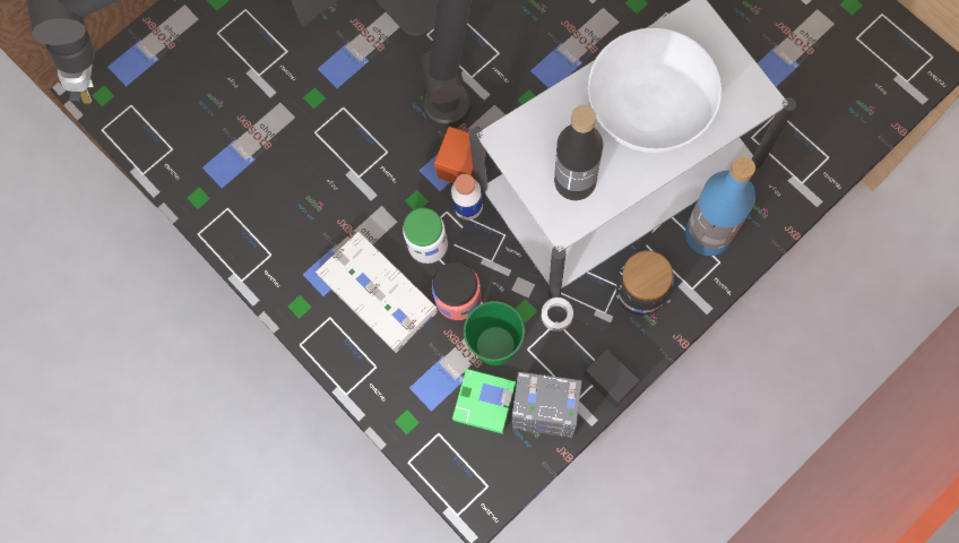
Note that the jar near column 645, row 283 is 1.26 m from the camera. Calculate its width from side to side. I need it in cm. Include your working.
Distance ≈ 126.0 cm (from the question)
Edges: (621, 271), (667, 294)
Apparent span = √((667 - 621)² + (294 - 271)²) = 51 px
Focal length ≈ 1140 px
True span = distance × apparent span / focal length = 126.0 × 51 / 1140 = 5.6 cm
